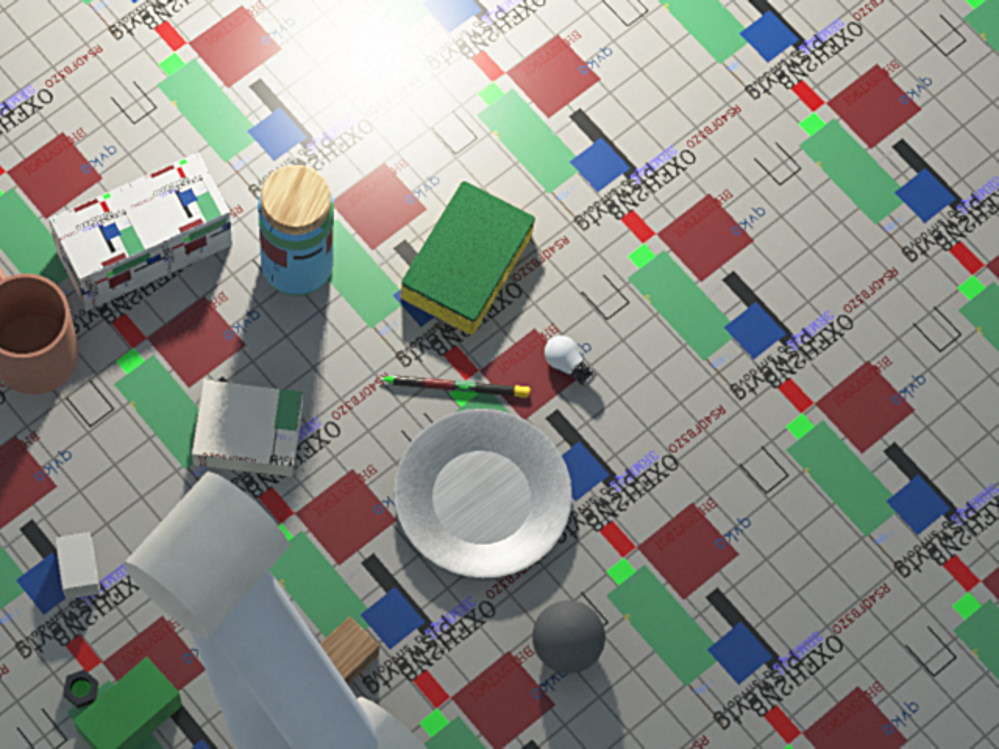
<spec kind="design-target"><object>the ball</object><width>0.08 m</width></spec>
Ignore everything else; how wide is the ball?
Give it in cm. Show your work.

Depth ≈ 201.0 cm
Opposite edges: (533, 637), (604, 637)
Size in pixels = 604 − 533 = 71 px
Focal length ≈ 2530 px
True size = depth × size in pixels / focal length = 201.0 × 71 / 2530 = 5.6 cm
